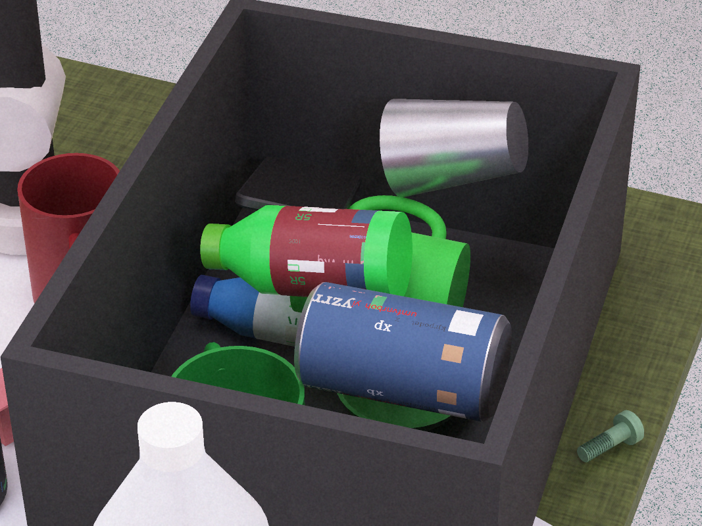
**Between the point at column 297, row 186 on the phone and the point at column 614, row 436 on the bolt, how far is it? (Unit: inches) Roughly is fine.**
11 inches

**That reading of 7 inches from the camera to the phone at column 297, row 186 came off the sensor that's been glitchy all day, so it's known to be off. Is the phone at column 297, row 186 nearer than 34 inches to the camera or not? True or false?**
false

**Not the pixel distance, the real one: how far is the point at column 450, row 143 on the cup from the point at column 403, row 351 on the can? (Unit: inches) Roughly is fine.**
8 inches

